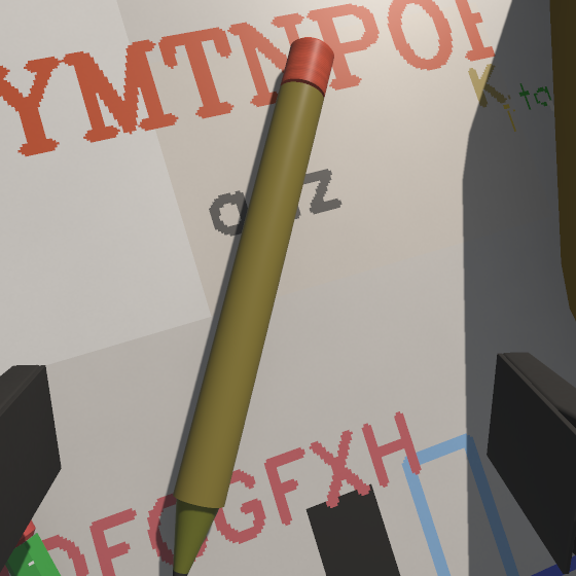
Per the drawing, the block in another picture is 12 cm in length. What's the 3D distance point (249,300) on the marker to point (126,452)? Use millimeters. approx. 48 millimetres
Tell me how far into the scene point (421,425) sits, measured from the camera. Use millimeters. approx. 152 millimetres
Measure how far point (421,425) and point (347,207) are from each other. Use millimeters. approx. 63 millimetres
